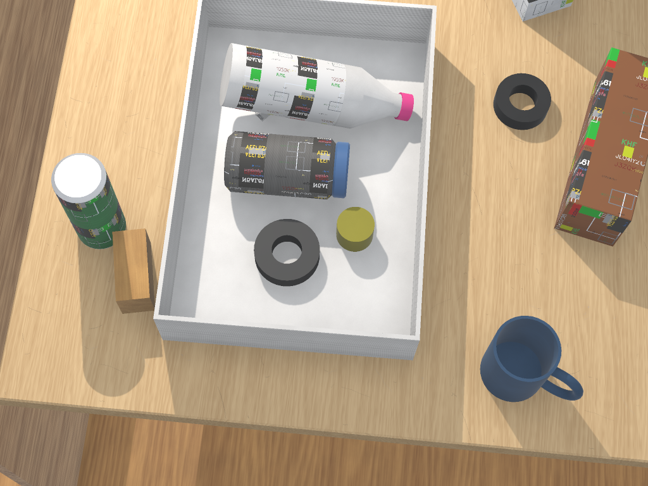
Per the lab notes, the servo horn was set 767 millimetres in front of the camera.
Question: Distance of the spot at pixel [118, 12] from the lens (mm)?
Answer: 1292 millimetres

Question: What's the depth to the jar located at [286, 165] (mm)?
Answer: 1153 millimetres

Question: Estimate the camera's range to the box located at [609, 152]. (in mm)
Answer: 1153 millimetres

